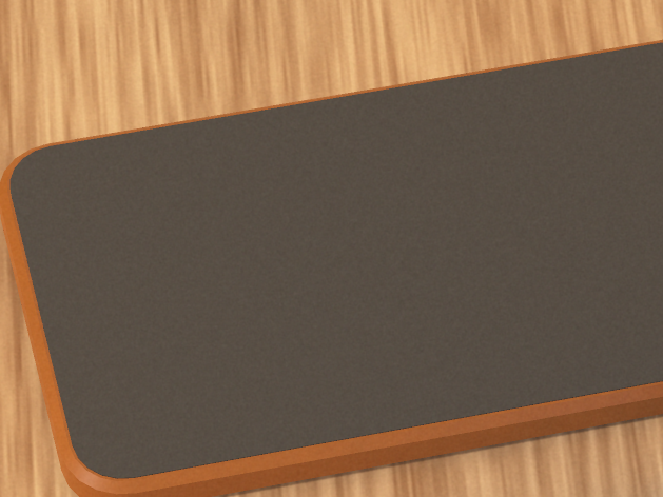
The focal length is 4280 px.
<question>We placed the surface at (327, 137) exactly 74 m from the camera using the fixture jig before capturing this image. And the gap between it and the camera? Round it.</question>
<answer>Roughly 74 centimetres. The 74 m figure must have the wrong number or unit.</answer>
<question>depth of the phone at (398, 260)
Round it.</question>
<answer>73 centimetres</answer>
